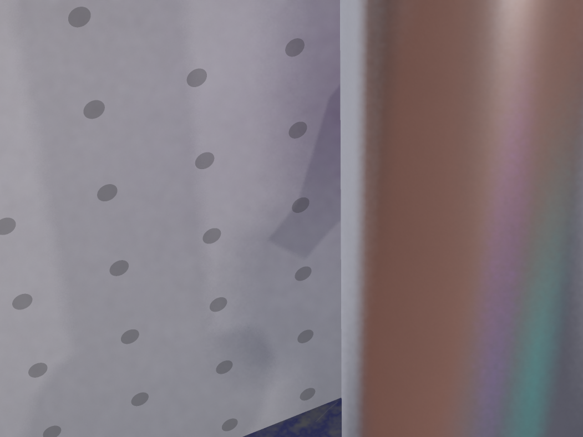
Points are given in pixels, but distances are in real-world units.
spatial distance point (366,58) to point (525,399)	9.7 cm
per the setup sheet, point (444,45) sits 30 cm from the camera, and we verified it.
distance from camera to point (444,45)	30 cm
